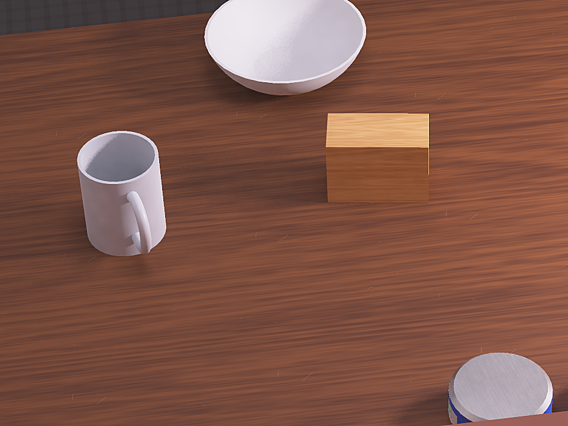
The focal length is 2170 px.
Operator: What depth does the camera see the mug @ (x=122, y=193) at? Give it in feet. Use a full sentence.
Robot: The mug @ (x=122, y=193) sits 6.3 feet from the camera.
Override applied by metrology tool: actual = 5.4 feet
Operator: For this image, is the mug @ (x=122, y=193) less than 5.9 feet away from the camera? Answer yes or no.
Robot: Yes
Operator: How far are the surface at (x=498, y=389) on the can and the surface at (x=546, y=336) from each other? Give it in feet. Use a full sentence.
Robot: Measured point to point, the surface at (x=498, y=389) on the can and the surface at (x=546, y=336) are 0.3 feet apart.
